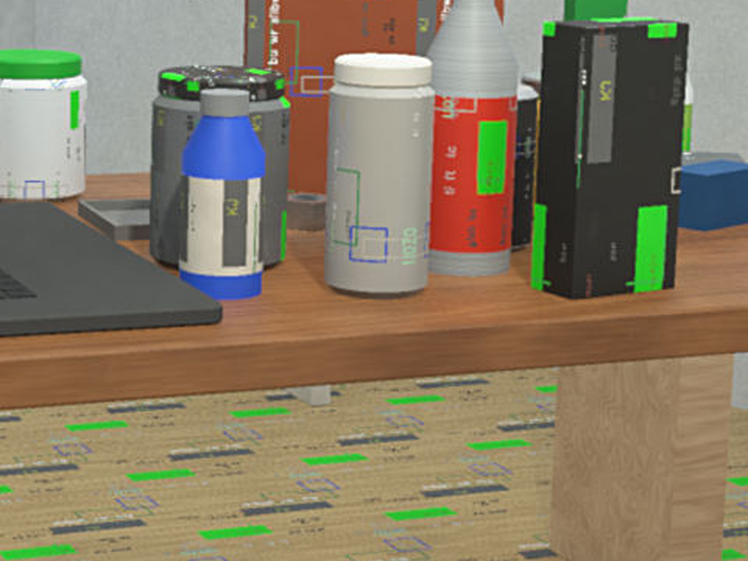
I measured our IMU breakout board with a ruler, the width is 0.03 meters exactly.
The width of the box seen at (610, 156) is 0.09 meters.
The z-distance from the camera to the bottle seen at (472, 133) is 1.47 meters.
